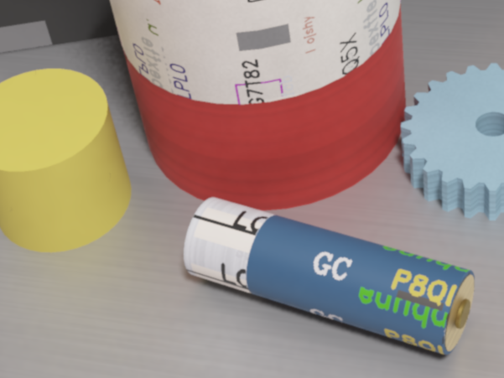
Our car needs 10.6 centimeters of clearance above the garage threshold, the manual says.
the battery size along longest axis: 7.2 centimeters
